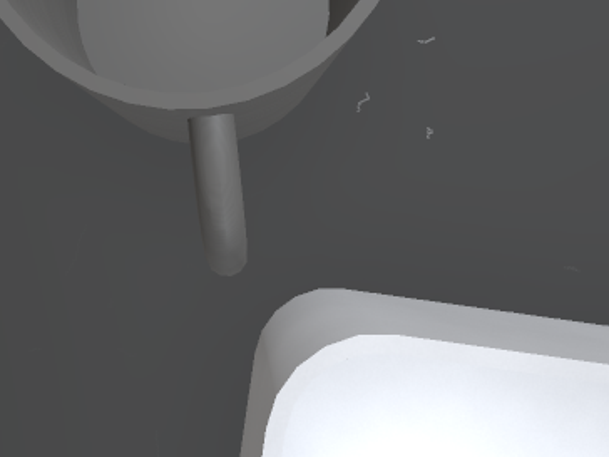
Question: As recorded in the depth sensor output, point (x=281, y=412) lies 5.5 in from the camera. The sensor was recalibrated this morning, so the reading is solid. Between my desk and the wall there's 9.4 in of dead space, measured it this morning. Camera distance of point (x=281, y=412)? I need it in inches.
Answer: I'll go with the given 5.5 in.

